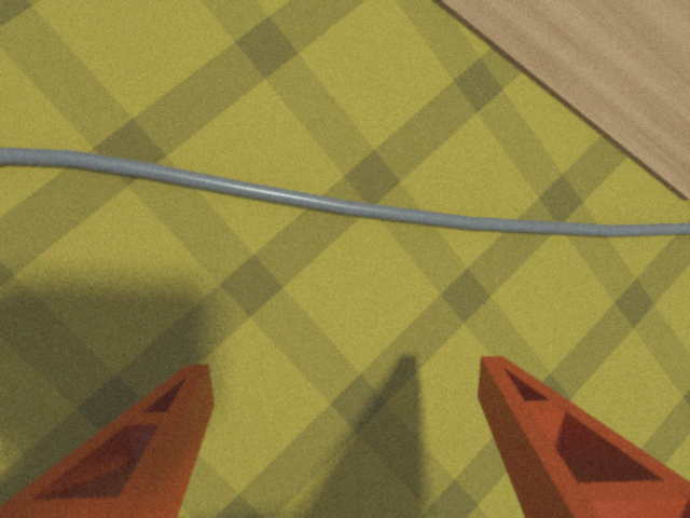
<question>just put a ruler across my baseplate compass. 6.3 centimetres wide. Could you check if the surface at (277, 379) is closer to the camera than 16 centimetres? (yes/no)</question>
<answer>yes</answer>
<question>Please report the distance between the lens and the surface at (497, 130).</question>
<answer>about 15 centimetres</answer>
